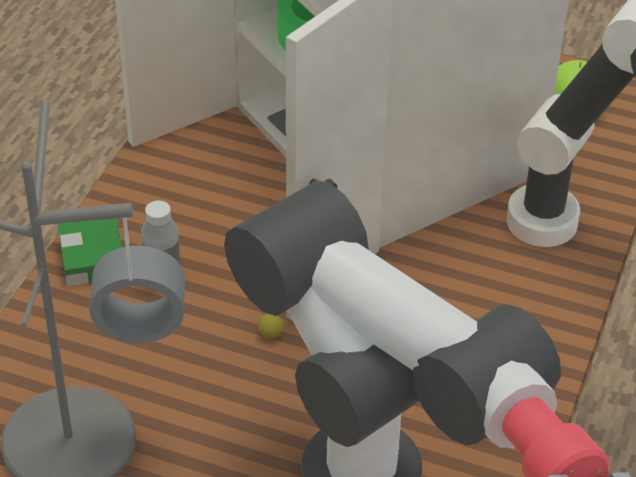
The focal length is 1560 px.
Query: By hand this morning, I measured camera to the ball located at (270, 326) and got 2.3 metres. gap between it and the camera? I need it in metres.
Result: 2.3 metres
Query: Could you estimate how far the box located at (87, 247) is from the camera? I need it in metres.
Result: roughly 2.4 metres
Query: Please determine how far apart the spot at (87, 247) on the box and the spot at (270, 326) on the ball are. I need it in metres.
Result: roughly 0.3 metres
